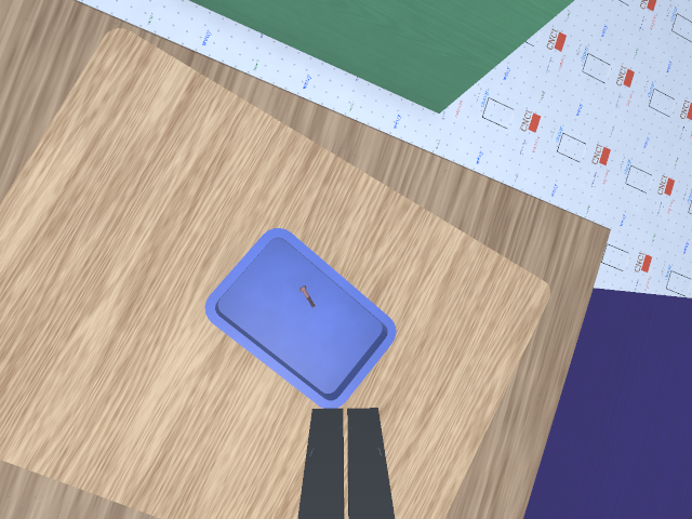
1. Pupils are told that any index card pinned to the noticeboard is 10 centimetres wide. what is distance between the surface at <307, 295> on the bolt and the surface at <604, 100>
118.2 centimetres
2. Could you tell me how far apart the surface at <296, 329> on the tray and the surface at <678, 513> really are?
52.6 centimetres
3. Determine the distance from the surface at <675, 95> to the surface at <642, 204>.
34 centimetres
